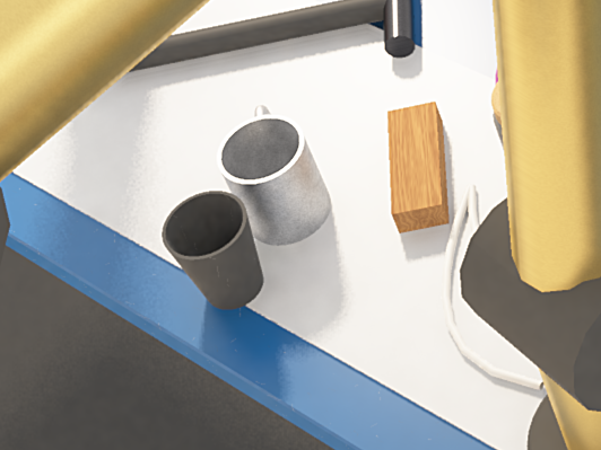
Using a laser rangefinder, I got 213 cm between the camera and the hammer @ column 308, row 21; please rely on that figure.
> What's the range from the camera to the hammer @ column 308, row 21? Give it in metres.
2.13m
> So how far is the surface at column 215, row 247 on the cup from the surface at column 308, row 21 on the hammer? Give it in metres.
around 0.27m
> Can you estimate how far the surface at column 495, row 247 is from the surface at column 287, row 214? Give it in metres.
around 0.41m
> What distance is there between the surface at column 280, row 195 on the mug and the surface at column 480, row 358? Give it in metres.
around 0.23m
